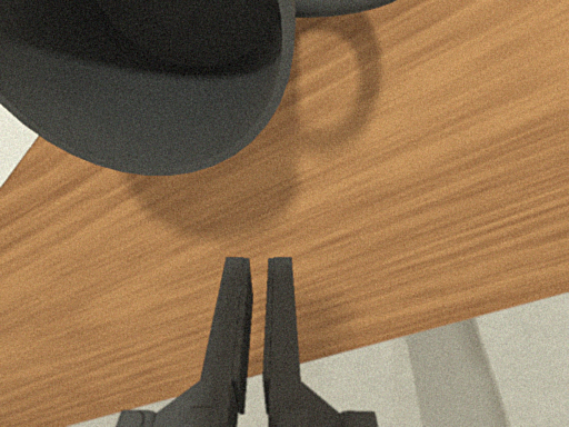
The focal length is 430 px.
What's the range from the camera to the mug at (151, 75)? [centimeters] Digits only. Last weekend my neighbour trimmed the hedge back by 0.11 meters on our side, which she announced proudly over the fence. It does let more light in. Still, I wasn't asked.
18.3

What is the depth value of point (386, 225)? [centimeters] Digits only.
26.6

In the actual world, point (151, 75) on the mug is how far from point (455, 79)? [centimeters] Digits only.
13.8

